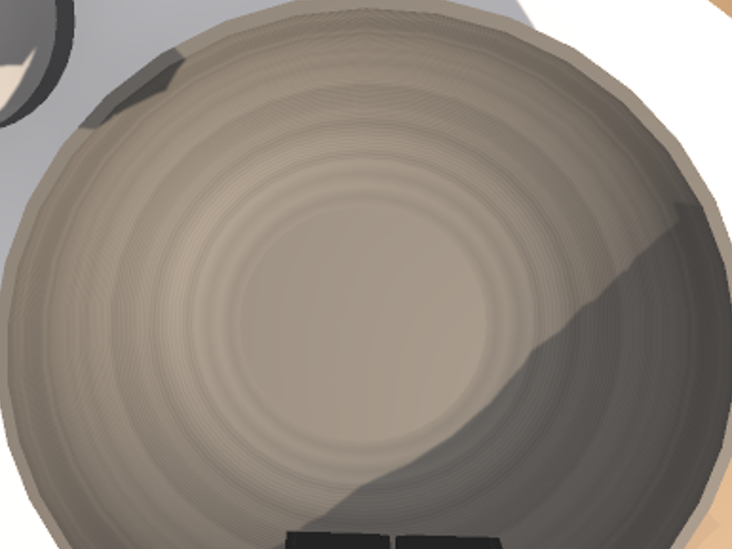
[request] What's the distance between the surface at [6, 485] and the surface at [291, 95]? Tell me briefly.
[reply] Looks like 15.1 cm.
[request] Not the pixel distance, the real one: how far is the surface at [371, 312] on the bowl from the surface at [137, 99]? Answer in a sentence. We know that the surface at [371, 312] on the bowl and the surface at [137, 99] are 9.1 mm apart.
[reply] Roughly 9.1 cm. The 9.1 mm figure must have the wrong number or unit.
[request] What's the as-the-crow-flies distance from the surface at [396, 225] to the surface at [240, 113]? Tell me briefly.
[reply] Roughly 5.4 cm.
